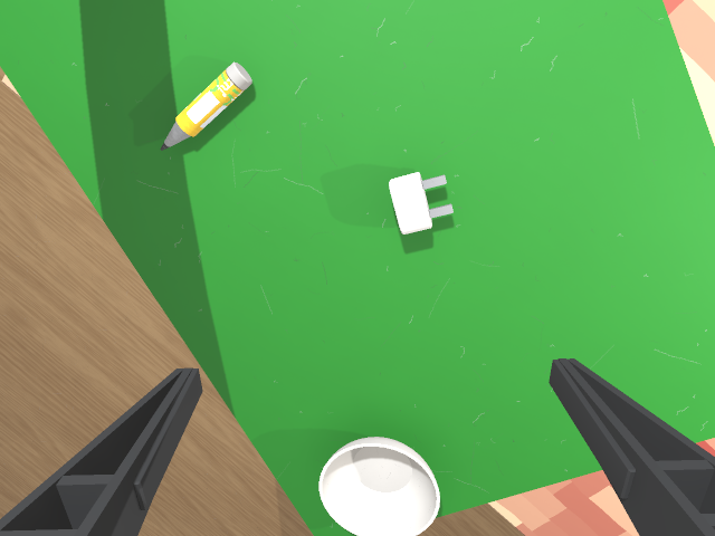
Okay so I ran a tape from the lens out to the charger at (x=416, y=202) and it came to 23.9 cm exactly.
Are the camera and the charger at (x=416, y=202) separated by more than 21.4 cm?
Yes.
